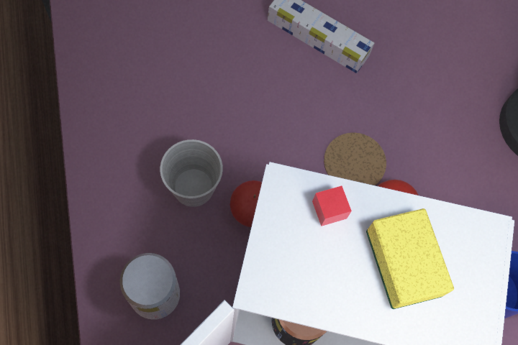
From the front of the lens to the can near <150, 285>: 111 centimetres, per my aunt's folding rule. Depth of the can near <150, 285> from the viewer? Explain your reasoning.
Distance ≈ 111.0 cm (as stated)
There's nothing to calculate: the depth is 111.0 cm.
